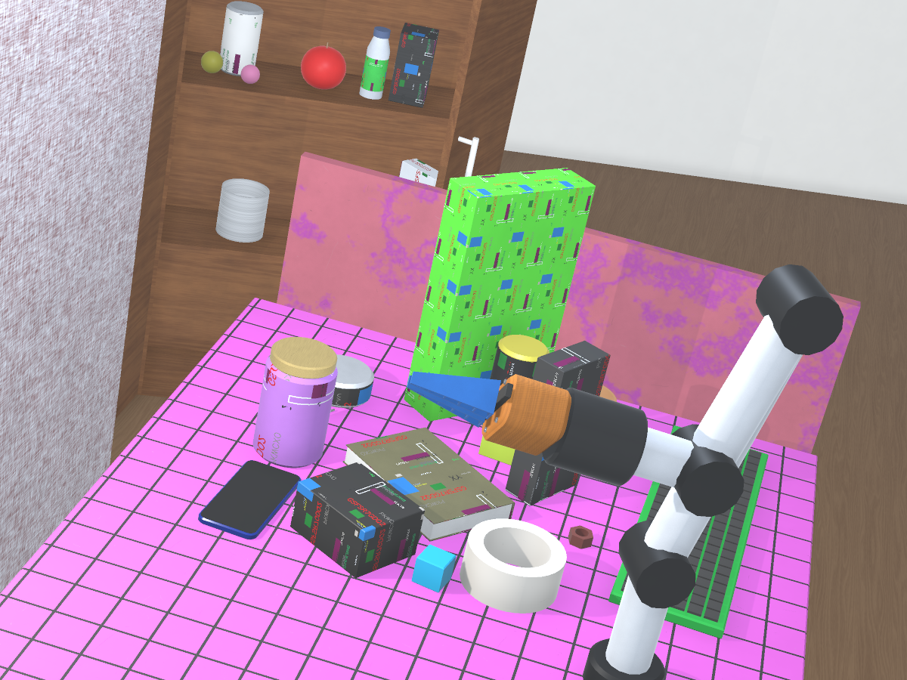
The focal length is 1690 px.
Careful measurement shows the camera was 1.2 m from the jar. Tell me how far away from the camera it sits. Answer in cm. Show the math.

Distance = 120.0 cm (given)
Answer: 120.0 cm
